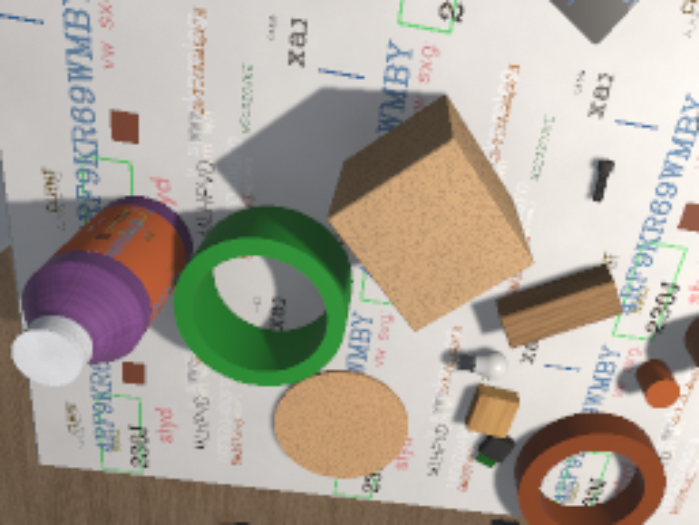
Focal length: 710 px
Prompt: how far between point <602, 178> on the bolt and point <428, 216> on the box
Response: around 13.3 cm

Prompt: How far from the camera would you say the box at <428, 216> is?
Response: around 33.5 cm

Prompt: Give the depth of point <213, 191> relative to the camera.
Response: around 43.7 cm

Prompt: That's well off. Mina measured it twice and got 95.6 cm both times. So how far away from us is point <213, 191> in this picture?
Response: 95.6 cm

